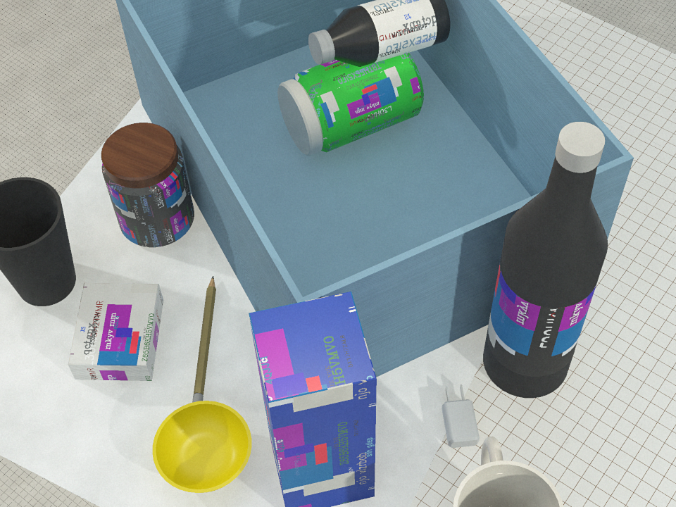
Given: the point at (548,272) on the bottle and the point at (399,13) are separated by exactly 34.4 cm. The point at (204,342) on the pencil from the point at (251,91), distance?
31.1 cm
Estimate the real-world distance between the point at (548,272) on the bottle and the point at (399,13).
34.4 cm
